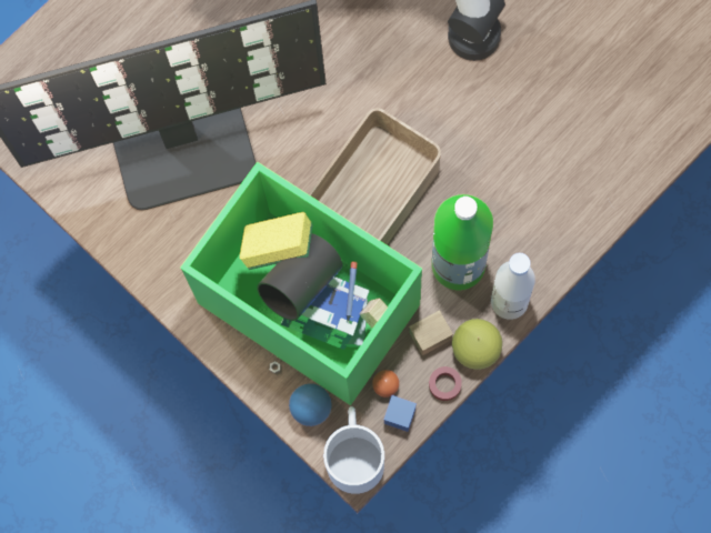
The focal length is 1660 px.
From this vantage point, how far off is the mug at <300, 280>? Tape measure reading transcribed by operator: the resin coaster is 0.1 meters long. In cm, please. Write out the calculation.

Real span ~ 13.5 cm
Opposite edges: (271, 308), (328, 243)
Span in pixels = sqrt((328 - 271)**2 + (308 - 243)**2) = 86 px
Depth = focal length * real span / span in pixels = 1660 * 13.5 / 86 = 260.6 cm
